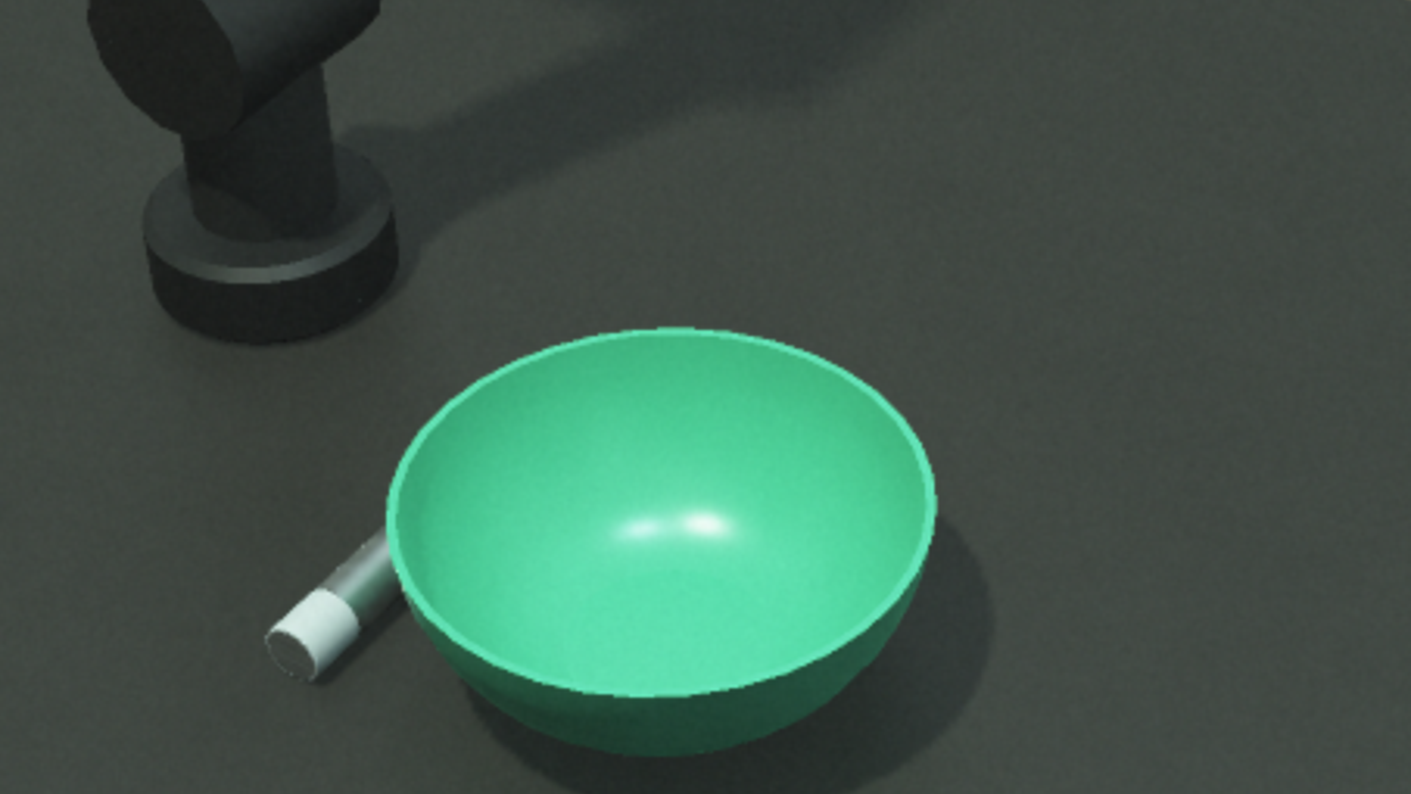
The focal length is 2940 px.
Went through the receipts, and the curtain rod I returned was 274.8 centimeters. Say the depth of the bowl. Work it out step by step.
Physical size ≈ 16.9 cm
Edges: (390, 543), (929, 543)
Size in the image = 929 - 390 = 539 px
Depth = focal length × physical size / size in the image = 2940 × 16.9 / 539 = 92.2 cm
